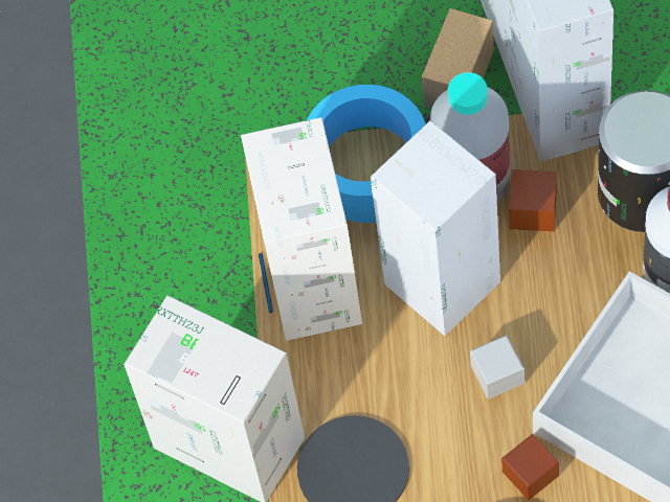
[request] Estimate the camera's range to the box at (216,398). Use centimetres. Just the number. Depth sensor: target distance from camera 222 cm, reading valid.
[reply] 222
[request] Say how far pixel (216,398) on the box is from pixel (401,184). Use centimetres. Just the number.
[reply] 23
